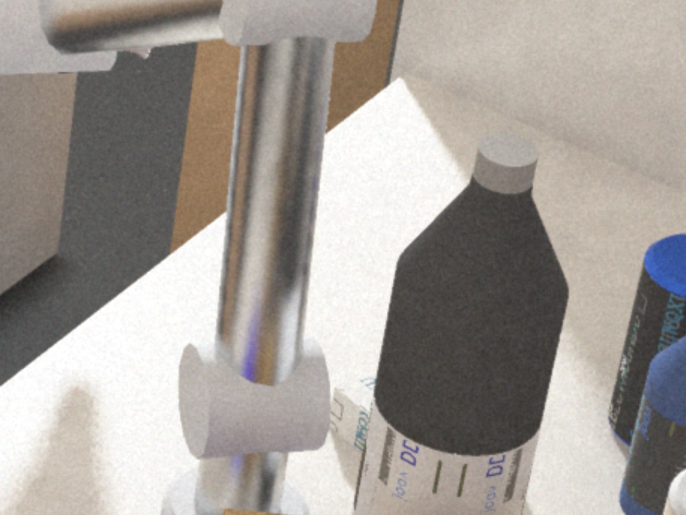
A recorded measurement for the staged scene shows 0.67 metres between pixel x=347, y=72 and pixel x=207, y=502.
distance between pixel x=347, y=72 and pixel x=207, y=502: 0.67 metres
